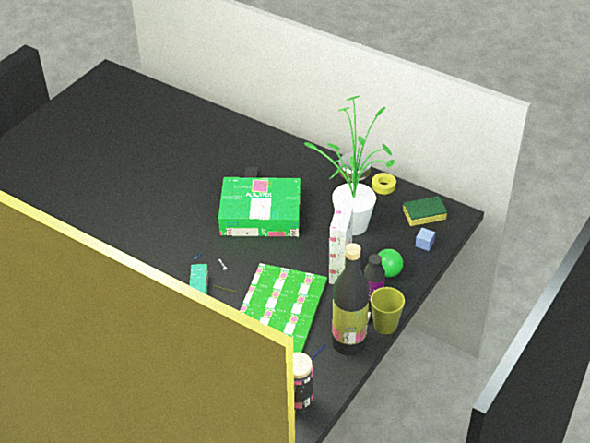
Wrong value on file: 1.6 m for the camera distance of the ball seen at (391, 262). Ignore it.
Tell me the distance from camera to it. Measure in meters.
2.23

